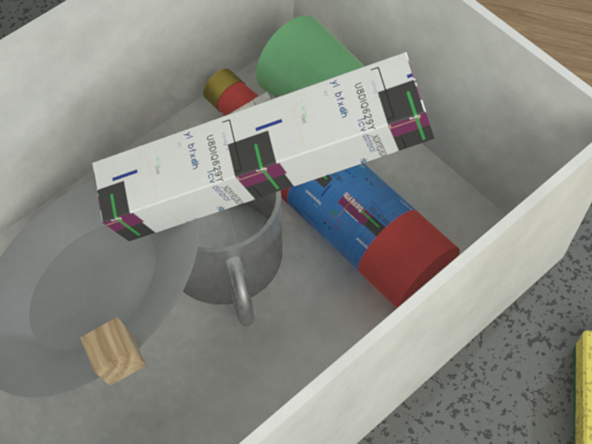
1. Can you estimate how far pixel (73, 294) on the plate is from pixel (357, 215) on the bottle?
About 19.7 cm.
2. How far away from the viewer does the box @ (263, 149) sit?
About 54.6 cm.
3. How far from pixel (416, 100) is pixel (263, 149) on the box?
About 9.2 cm.
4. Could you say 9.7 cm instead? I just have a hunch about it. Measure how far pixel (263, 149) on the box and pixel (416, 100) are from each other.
About 9.2 cm.
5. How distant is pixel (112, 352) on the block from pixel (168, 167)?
About 11.6 cm.
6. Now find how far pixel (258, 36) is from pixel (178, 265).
About 26.8 cm.
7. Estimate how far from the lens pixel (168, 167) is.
About 55.9 cm.
